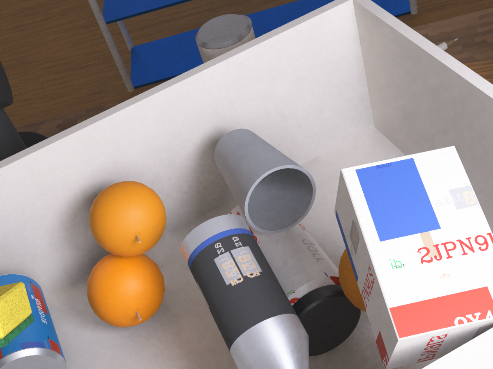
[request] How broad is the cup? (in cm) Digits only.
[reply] 6.2
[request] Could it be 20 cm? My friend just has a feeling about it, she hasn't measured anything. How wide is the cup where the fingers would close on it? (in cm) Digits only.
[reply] 6.2
